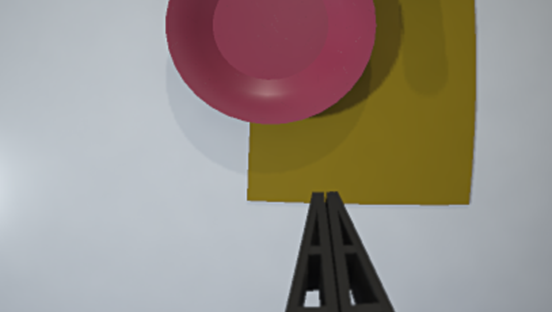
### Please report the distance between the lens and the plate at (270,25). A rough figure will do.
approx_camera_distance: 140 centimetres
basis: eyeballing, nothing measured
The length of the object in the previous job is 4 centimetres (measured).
36 centimetres

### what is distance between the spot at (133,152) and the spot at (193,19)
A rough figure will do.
14 centimetres

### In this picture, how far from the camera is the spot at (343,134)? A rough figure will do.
37 centimetres

